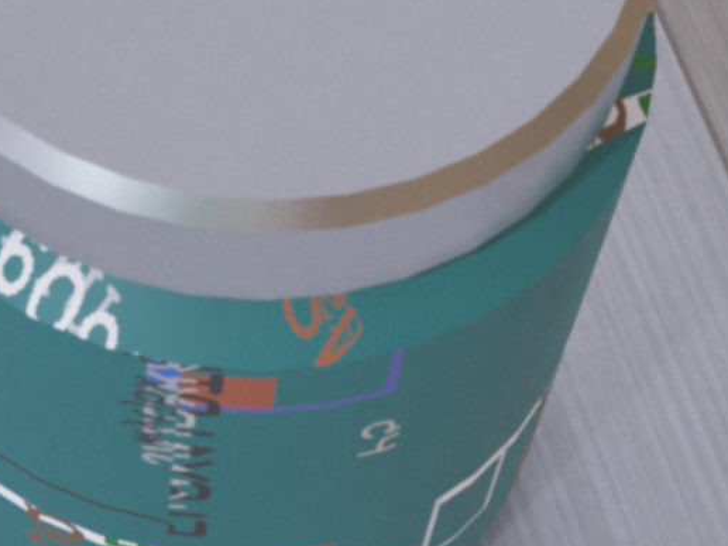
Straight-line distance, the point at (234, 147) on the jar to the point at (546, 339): 5.1 centimeters.
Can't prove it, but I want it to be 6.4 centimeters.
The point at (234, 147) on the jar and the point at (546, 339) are 5.1 centimeters apart.
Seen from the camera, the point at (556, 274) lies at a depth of 22.8 centimeters.
